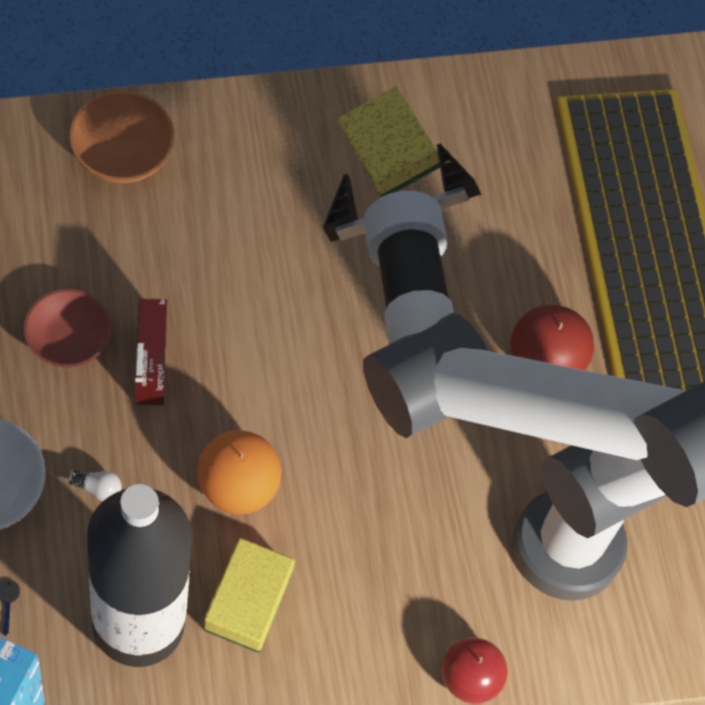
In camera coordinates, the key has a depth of 6 ft.
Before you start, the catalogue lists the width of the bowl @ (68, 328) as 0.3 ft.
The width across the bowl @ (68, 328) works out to 0.3 ft.
